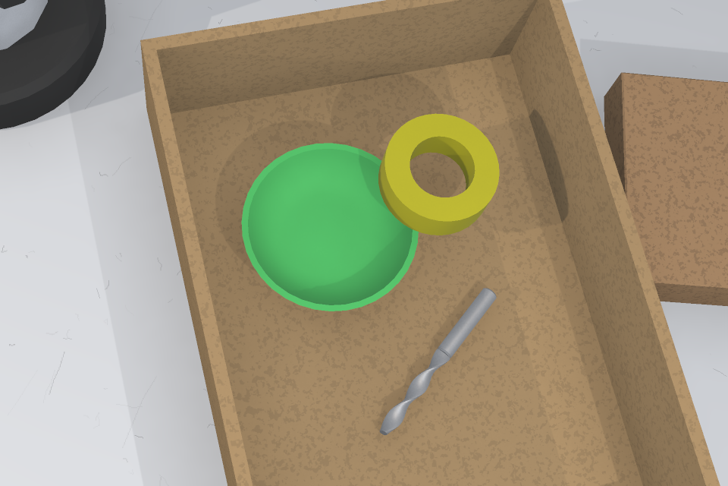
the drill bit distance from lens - 61 cm
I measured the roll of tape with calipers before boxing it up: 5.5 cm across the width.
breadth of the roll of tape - 5.5 cm
